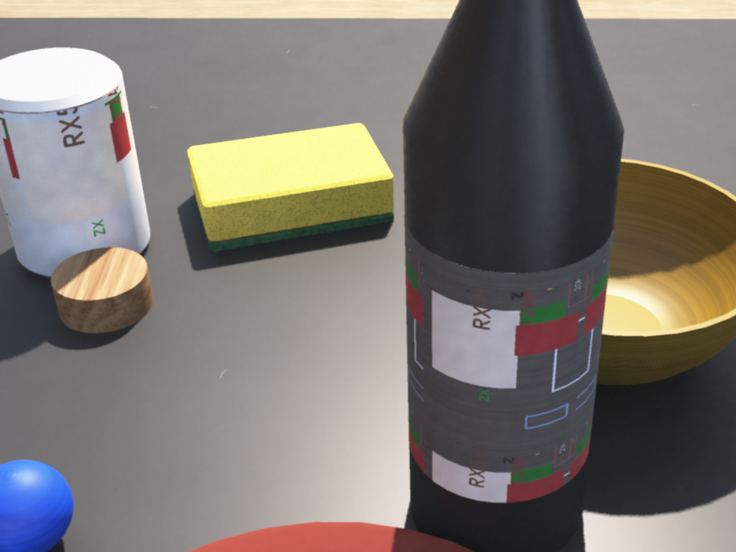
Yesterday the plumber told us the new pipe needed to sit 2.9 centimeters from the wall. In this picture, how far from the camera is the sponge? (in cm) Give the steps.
Actual size ≈ 11.4 cm
Opposite edges: (195, 200), (388, 168)
Size in the image = √((388 − 195)² + (200 − 168)²) = 196 px
Focal length ≈ 1090 px
Distance from the camera = focal length × actual size / size in the image = 1090 × 11.4 / 196 = 63.4 cm
